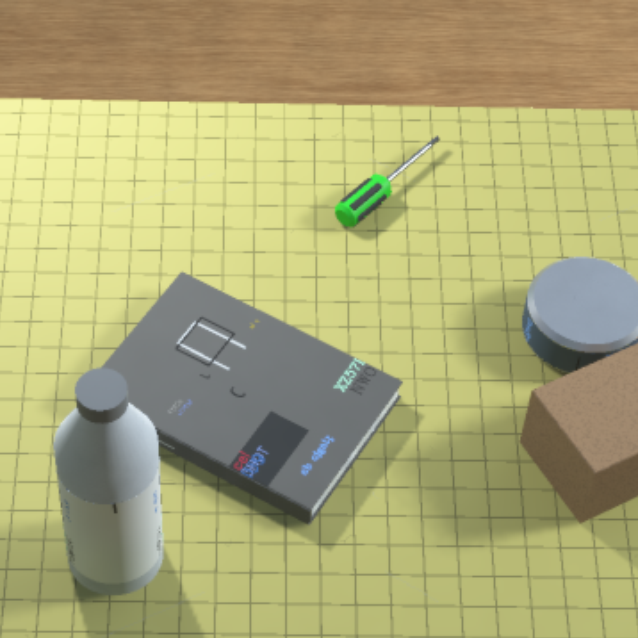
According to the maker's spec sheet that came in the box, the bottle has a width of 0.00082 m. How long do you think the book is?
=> 0.185 m.
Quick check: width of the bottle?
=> 0.00082 m can't be right. It looks like about 0.059 m.
